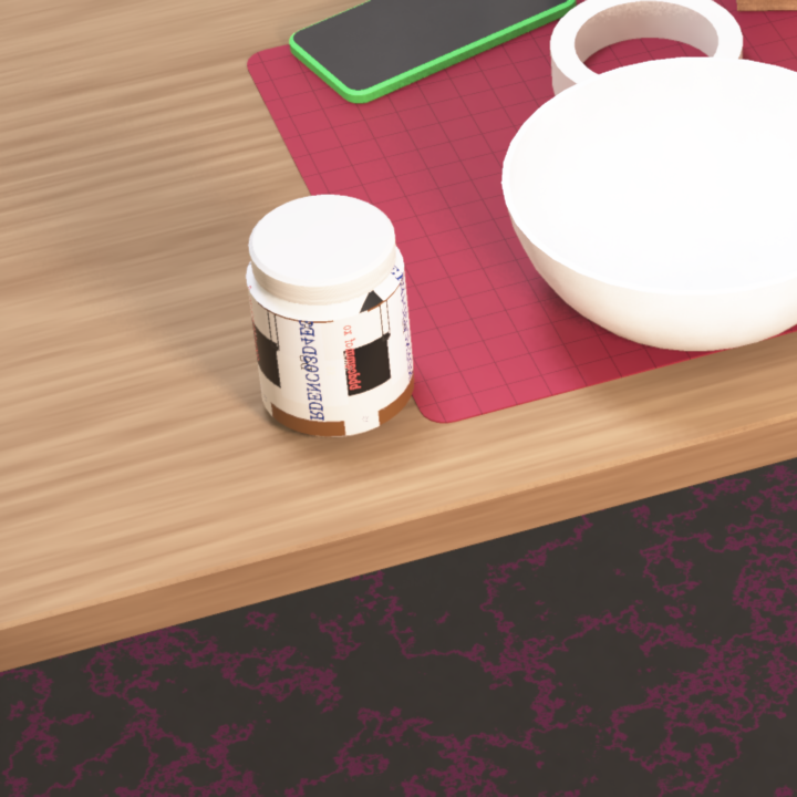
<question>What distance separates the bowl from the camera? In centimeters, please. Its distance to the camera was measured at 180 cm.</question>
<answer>180 cm.</answer>
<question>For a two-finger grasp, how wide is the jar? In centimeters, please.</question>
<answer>7 cm.</answer>
